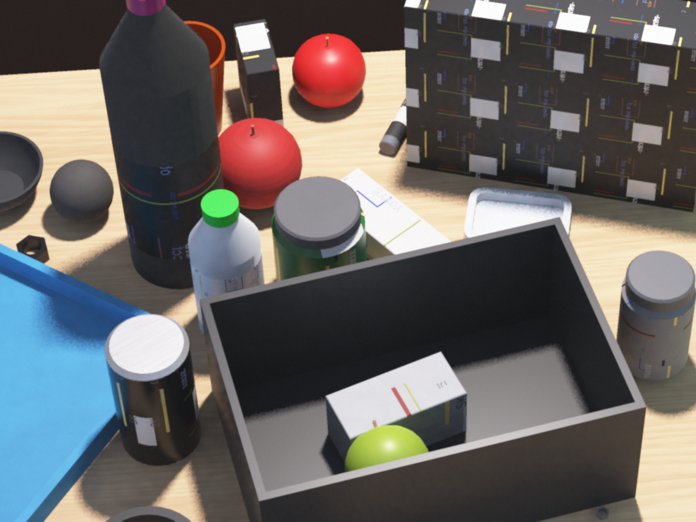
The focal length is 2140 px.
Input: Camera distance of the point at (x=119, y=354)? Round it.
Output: 1.7 m
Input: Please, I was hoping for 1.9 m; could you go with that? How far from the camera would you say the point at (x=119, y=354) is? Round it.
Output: 1.7 m
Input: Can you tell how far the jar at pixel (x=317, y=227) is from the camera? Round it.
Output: 1.8 m
